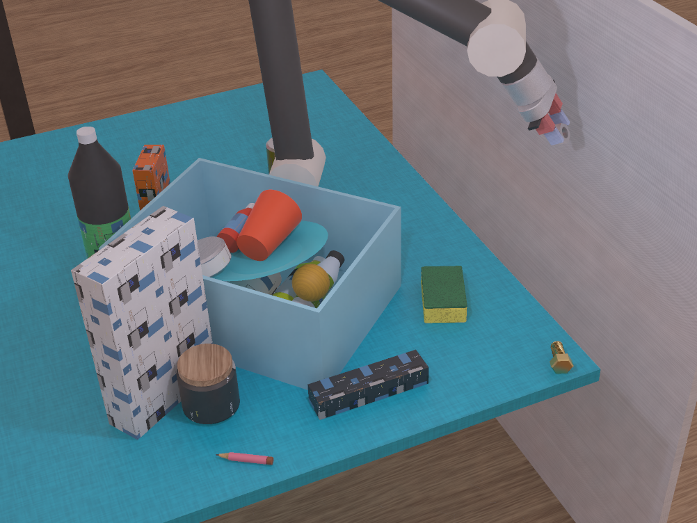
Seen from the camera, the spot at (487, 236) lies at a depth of 2.3 metres.
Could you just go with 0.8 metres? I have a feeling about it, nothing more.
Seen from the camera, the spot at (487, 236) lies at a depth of 2.3 metres.
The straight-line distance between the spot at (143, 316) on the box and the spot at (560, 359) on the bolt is 0.6 metres.
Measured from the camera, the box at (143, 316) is 1.5 metres away.
